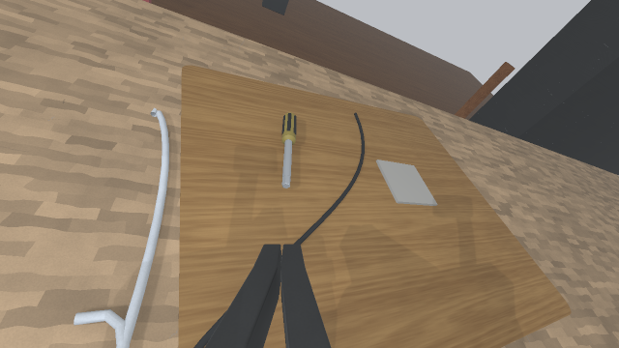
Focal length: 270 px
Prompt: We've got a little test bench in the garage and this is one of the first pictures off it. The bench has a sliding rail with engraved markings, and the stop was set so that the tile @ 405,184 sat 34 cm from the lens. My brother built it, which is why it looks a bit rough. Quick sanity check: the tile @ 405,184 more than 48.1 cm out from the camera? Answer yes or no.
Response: no

